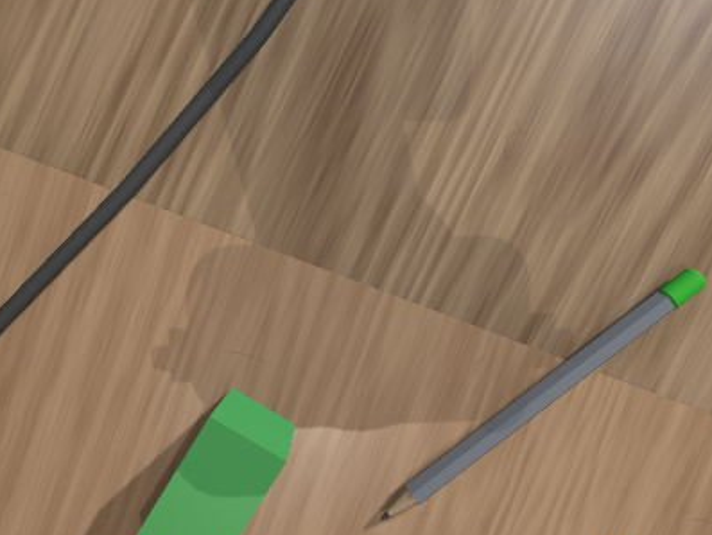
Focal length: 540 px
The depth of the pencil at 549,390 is 17 cm.
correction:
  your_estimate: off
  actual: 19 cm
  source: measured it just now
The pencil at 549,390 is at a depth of 19 cm.
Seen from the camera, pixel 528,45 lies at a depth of 19.7 cm.
